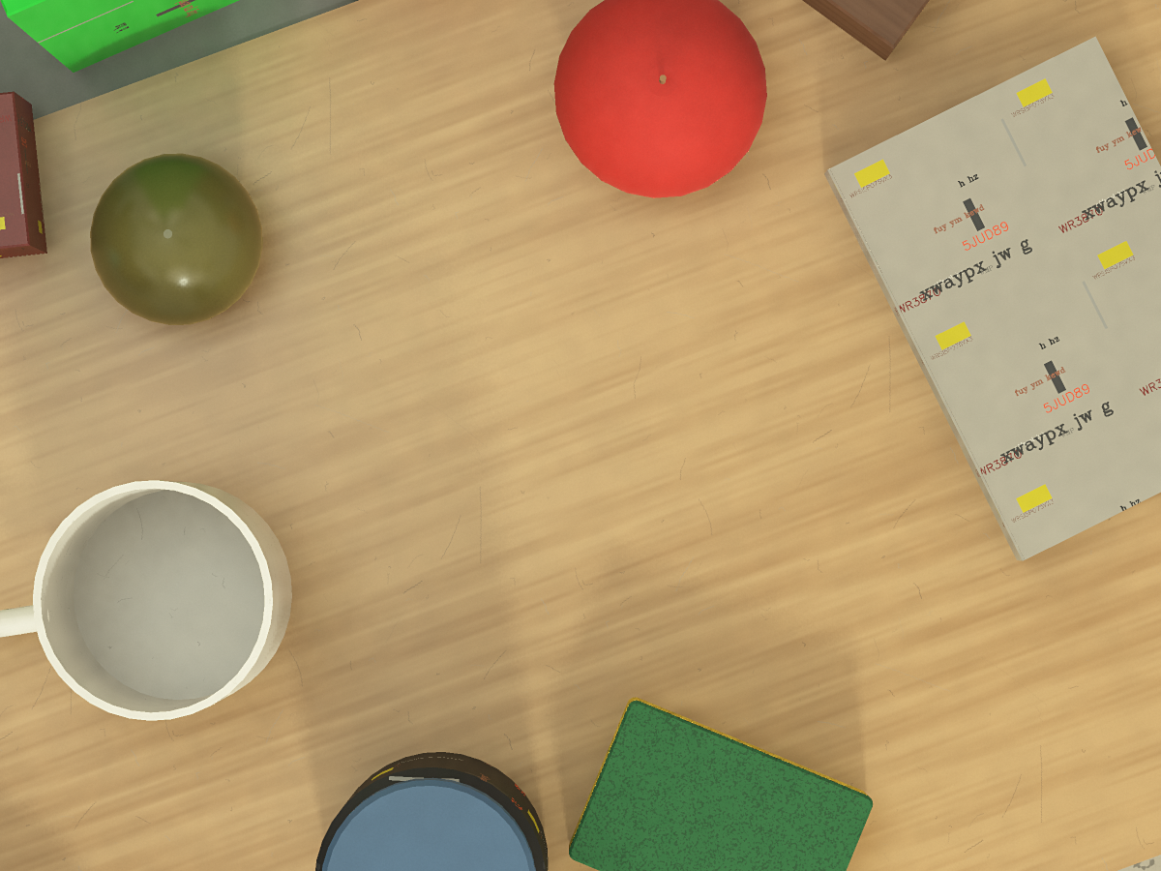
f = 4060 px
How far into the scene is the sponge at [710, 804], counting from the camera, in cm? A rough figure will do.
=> 157 cm.
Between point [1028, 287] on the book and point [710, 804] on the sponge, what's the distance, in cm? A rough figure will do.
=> 24 cm.
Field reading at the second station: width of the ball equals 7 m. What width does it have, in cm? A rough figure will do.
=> It looks closer to 7 cm, so I'd double-check that 7 m.
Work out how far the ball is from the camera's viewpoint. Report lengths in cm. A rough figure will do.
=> 154 cm.
